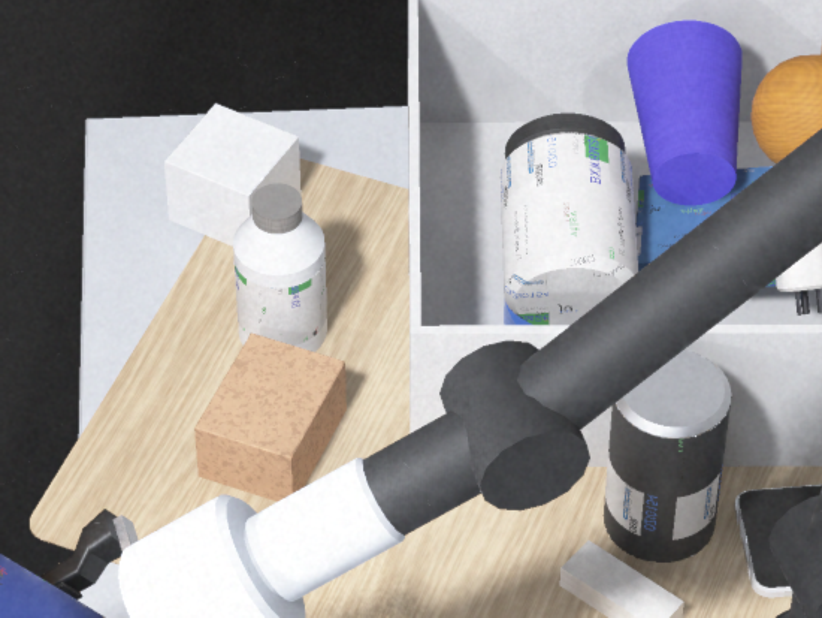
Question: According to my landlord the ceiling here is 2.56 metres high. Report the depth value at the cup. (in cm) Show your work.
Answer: True size: about 6.3 cm
Endpoints: (637, 112), (739, 112)
Apparent size = 739 - 637 = 102 px
Focal length: about 2890 px
Depth = focal length * true size / apparent size = 2890 * 6.3 / 102 = 178.5 cm
